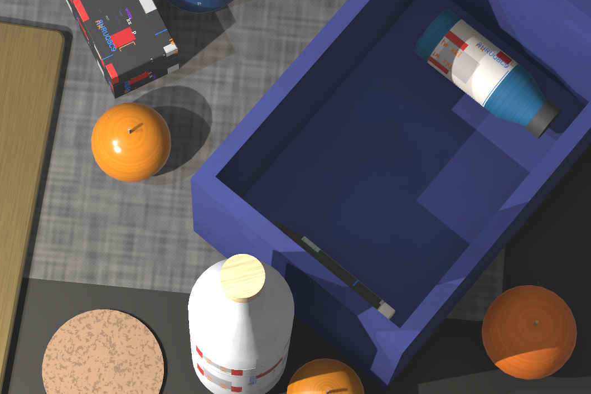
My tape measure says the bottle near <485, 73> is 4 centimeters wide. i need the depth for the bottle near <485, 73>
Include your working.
True span = 4.0 cm (from the question)
Edges: (472, 97), (506, 54)
Span in the image = √((506 - 472)² + (97 - 54)²) = 55 px
Focal length ≈ 2180 px
Distance = focal length × true span / span in the image = 2180 × 4.0 / 55 = 158.5 cm
